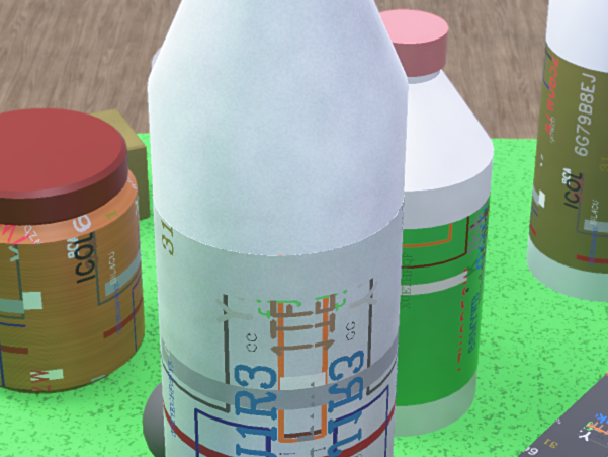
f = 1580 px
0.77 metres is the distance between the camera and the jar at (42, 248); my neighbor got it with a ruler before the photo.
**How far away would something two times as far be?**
1.54 metres

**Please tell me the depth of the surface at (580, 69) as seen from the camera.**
0.835 metres

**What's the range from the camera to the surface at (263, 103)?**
0.55 metres

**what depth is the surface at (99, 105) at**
3.388 metres

